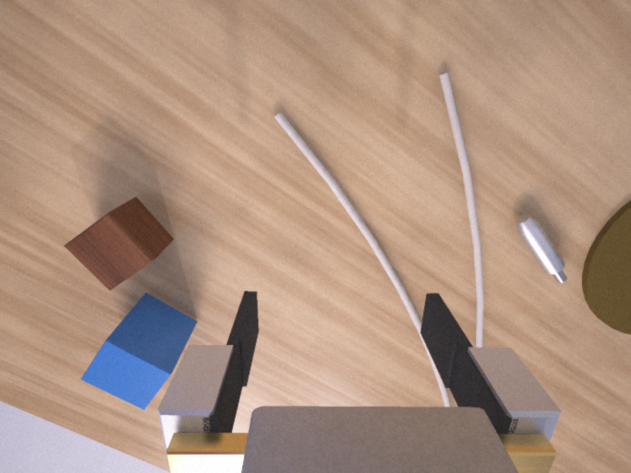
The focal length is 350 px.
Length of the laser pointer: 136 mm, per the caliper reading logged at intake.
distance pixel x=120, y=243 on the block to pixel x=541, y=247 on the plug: 212 mm
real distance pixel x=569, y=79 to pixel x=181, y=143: 190 mm
